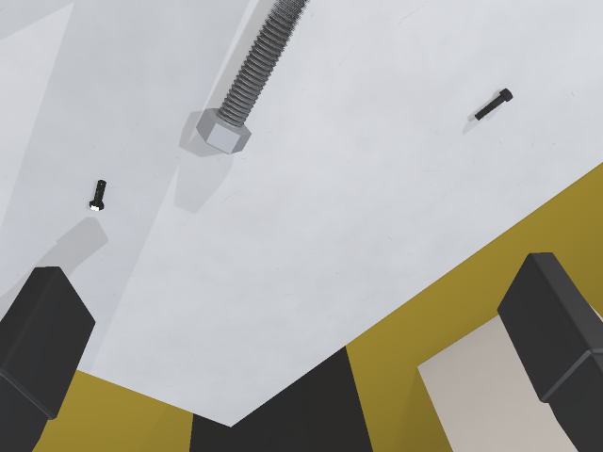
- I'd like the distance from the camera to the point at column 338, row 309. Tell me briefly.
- Somewhere near 16.5 inches.
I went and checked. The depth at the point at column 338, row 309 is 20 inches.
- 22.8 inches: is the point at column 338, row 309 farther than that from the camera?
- nope
